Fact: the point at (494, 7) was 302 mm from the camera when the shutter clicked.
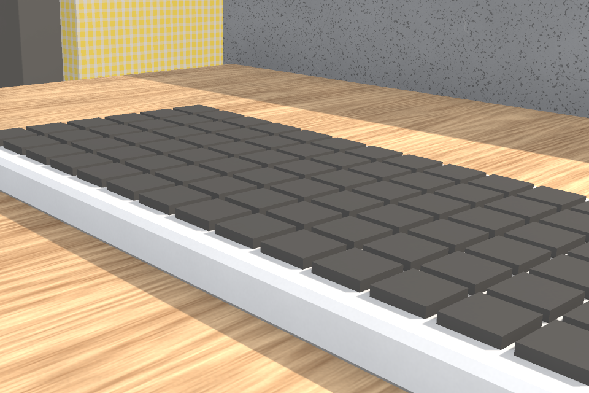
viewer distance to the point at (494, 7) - 302 mm
